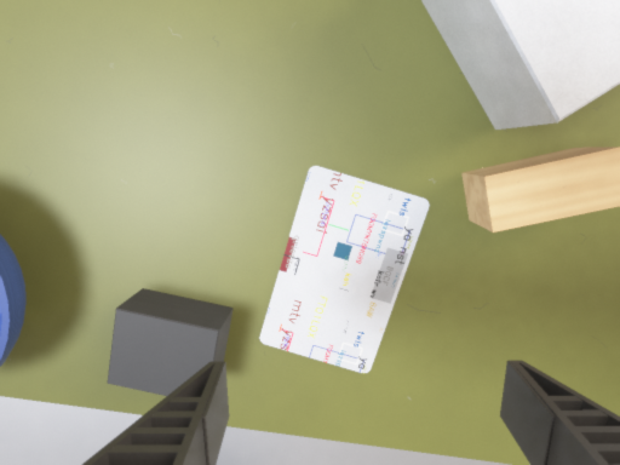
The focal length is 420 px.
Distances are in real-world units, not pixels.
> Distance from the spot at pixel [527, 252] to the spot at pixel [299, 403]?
around 126 millimeters
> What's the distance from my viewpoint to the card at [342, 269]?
around 187 millimeters
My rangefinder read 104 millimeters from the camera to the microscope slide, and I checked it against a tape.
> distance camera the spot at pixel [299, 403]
around 202 millimeters
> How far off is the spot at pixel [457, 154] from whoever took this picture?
around 176 millimeters
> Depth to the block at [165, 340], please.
around 170 millimeters
